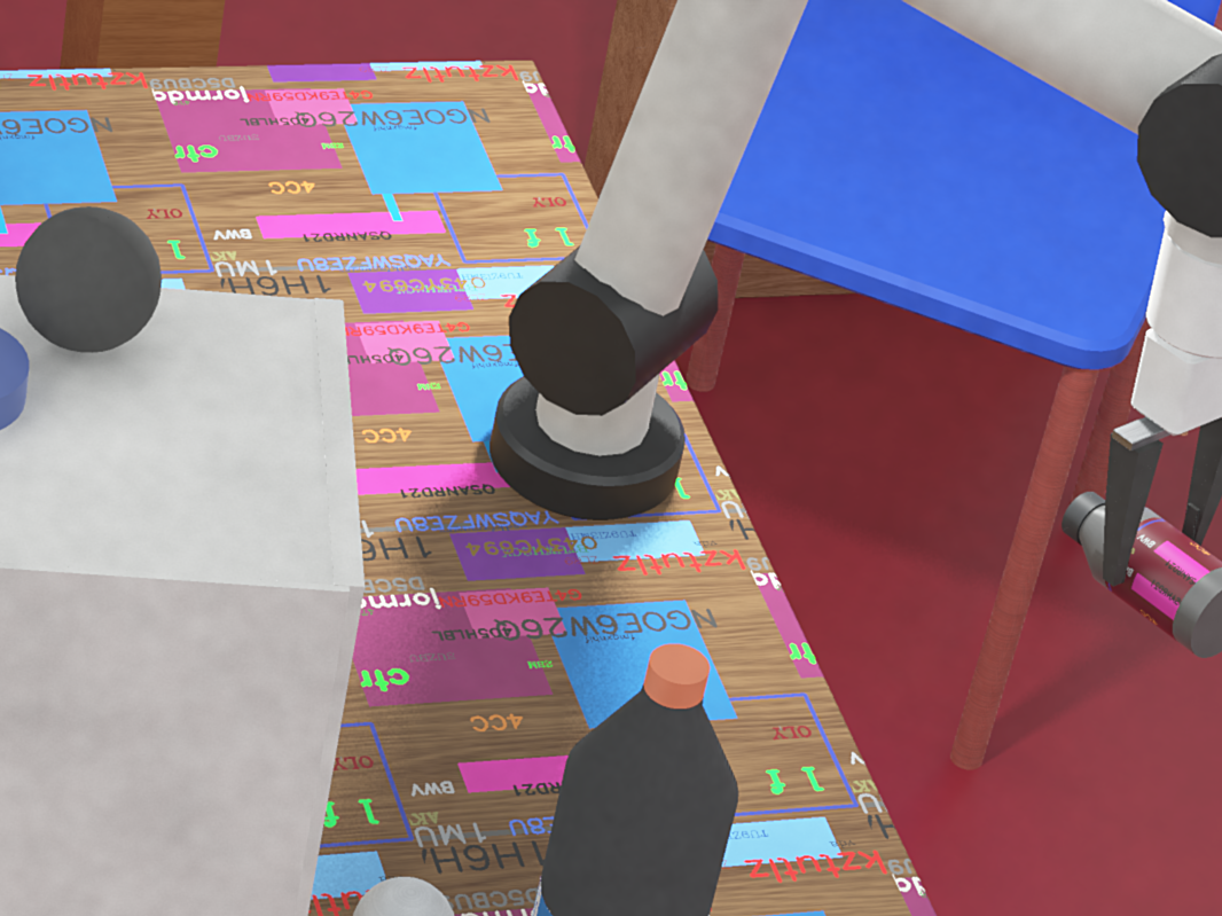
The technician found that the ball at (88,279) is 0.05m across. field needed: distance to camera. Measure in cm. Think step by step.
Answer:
Actual size ~ 5.0 cm (as stated)
Edges: (15, 279), (161, 279)
Size in pixels = 161 - 15 = 146 px
Focal length ~ 4280 px
Distance from the camera = focal length * actual size / size in pixels = 4280 * 5.0 / 146 = 146.6 cm
